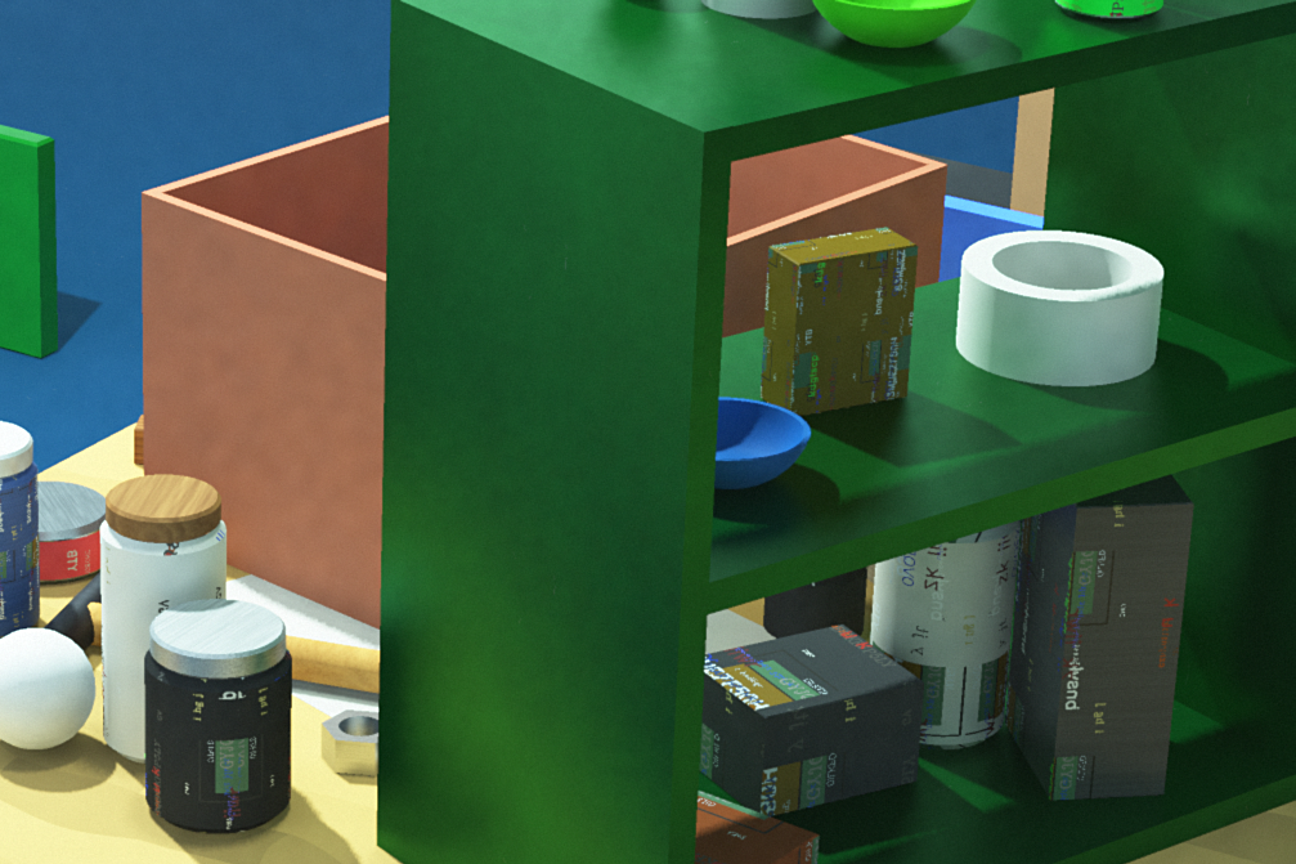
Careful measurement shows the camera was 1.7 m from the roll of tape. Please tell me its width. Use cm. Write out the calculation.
Depth ≈ 170.0 cm (as stated)
Edges: (959, 300), (1159, 316)
Size in pixels = √((1159 − 959)² + (316 − 300)²) = 201 px
Focal length ≈ 4280 px
Real size = depth × size in pixels / focal length = 170.0 × 201 / 4280 = 8.0 cm
